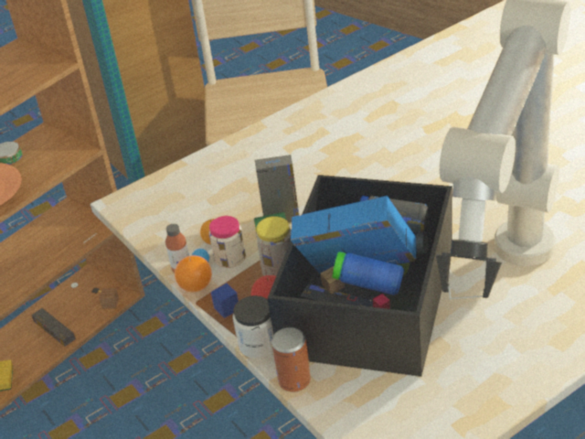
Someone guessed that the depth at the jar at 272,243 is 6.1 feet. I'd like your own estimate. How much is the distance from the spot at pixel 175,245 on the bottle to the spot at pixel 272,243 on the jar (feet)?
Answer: 0.8
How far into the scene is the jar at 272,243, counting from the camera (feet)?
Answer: 7.3
